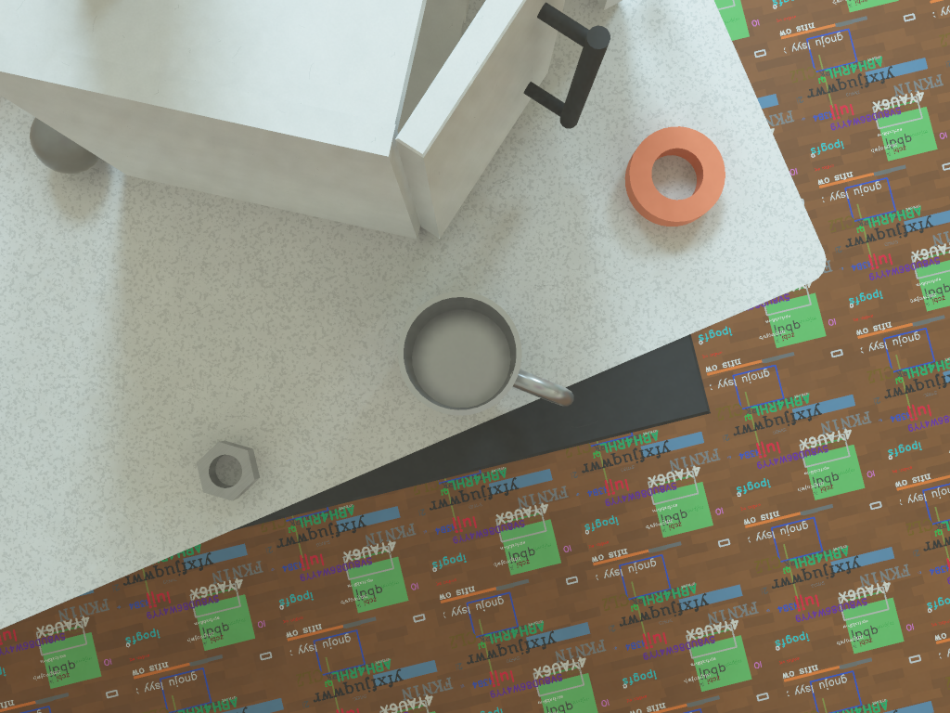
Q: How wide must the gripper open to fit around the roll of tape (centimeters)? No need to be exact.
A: About 6 cm.
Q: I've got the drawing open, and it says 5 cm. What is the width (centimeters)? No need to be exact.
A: 5 cm.
